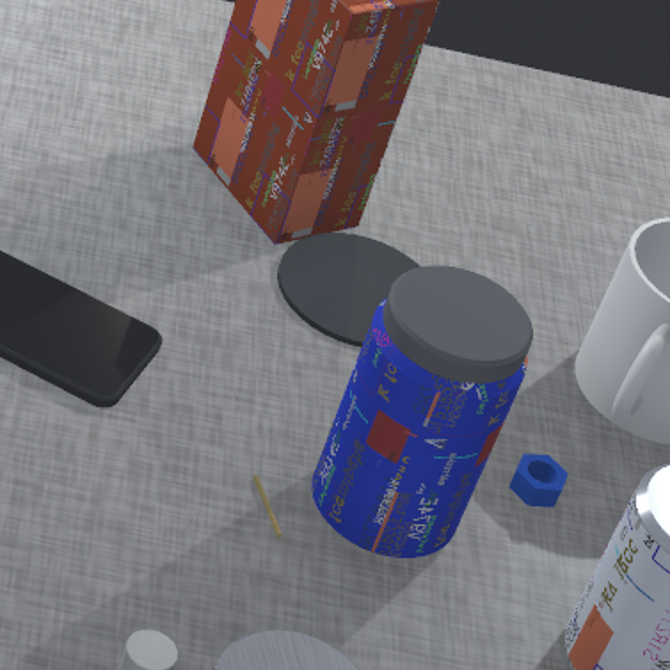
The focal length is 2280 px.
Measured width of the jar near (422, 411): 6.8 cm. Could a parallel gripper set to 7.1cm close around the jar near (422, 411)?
Yep

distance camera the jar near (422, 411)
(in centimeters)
~98.8cm

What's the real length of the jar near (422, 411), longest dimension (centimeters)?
~13.6cm

